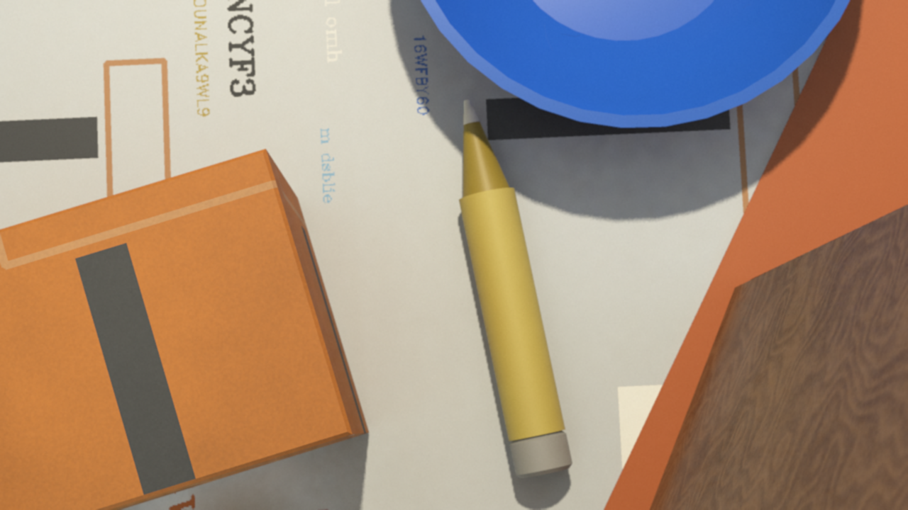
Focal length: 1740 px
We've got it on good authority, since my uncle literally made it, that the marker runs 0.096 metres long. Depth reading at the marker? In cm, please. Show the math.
True size = 9.6 cm, as given
Opposite edges: (466, 100), (545, 473)
Size in pixels = √((545 - 466)² + (473 - 100)²) = 381 px
Depth = focal length × true size / size in pixels = 1740 × 9.6 / 381 = 43.8 cm
